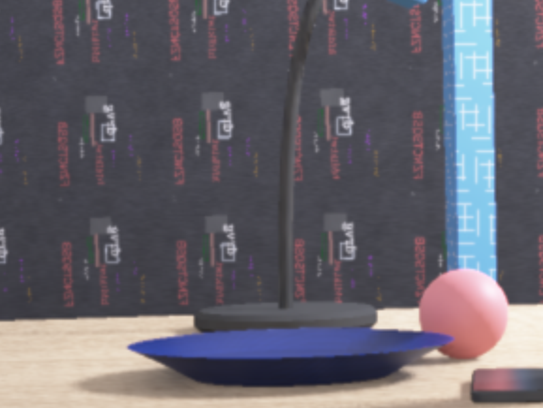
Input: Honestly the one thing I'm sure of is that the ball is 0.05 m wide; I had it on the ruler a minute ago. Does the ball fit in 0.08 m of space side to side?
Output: yes
